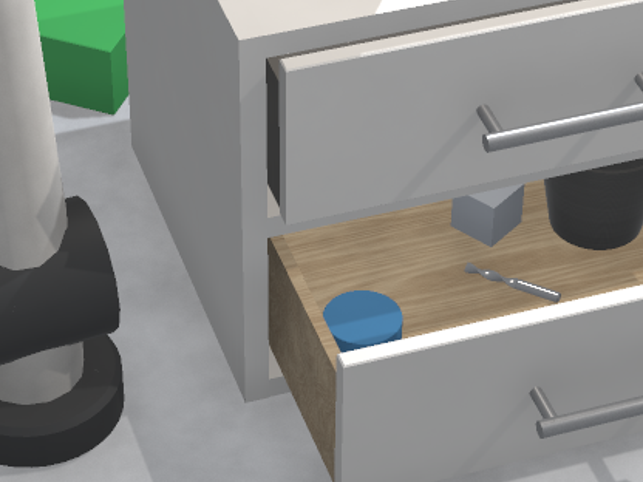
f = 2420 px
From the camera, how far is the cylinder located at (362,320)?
About 5 feet
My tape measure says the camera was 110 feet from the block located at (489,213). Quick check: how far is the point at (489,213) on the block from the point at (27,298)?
About 1.1 feet
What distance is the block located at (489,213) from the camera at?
About 5.3 feet, going by the photo. Is 110 feet a typo?
